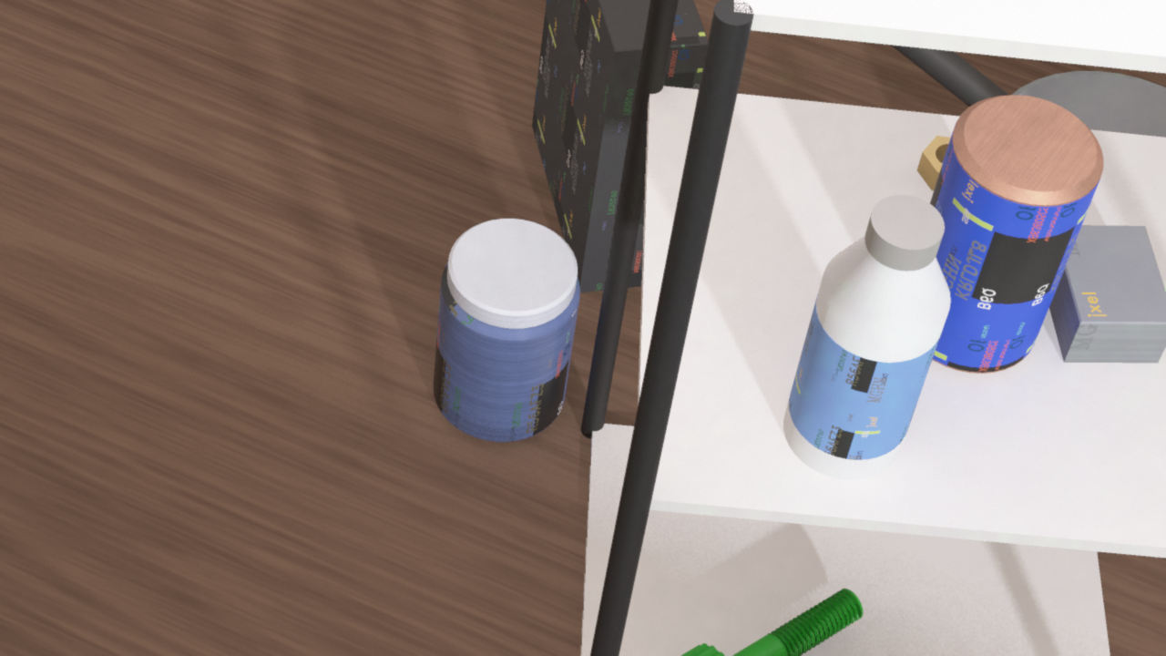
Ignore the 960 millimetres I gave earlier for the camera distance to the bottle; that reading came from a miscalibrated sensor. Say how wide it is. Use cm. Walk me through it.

Depth ~ 93.9 cm
Edge pixels: (812, 316), (933, 357)
Size in pixels = sqrt((933 - 812)**2 + (357 - 316)**2) = 128 px
Focal length ~ 2250 px
Actual size = depth * size in pixels / focal length = 93.9 * 128 / 2250 = 5.3 cm
